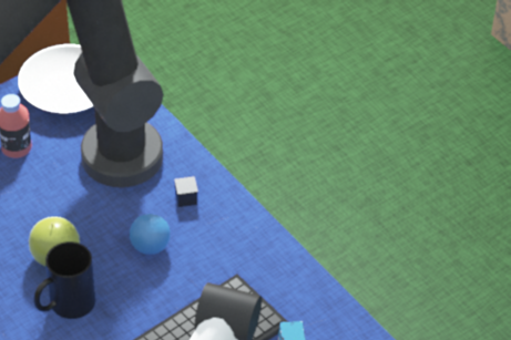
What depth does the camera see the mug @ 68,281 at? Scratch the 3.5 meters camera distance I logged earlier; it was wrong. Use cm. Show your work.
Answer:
True span ≈ 12.0 cm
Edges: (60, 315), (79, 244)
Span in the image = √((79 − 60)² + (315 − 244)²) = 73 px
Focal length ≈ 1670 px
Distance = focal length × true span / span in the image = 1670 × 12.0 / 73 = 274.5 cm
